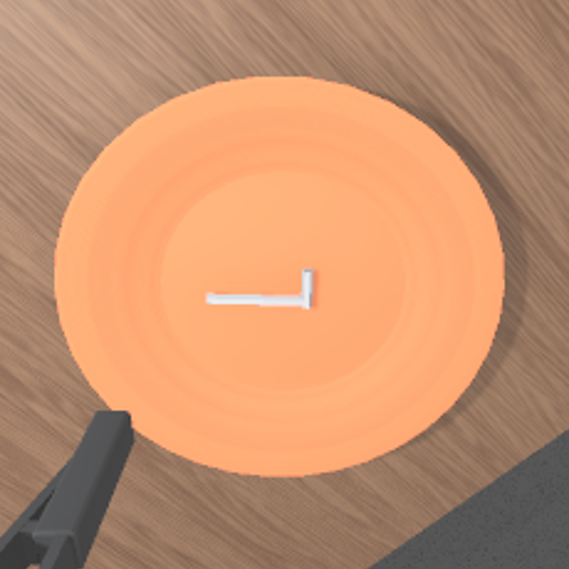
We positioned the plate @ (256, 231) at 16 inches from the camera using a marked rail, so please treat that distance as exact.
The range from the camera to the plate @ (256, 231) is 16 inches.
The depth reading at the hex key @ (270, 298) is 16.7 inches.
